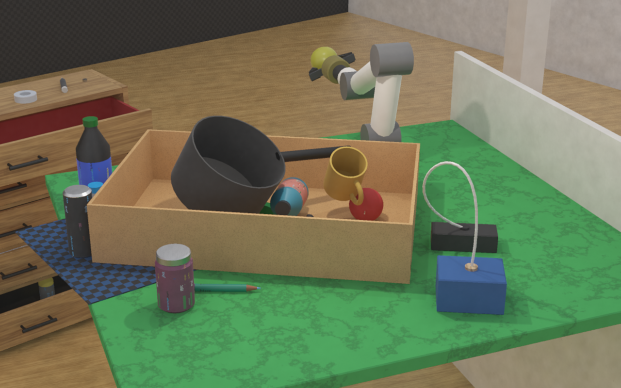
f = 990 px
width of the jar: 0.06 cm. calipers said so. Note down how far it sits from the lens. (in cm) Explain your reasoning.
0.06 cm can't be right, so I'll go by the picture.
Real size ≈ 6.3 cm
Edges: (156, 279), (193, 277)
Apparent size = sqrt((193 - 156)^2 + (279 - 277)^2) = 37 px
Depth = focal length * real size / apparent size = 990 * 6.3 / 37 = 168.6 cm
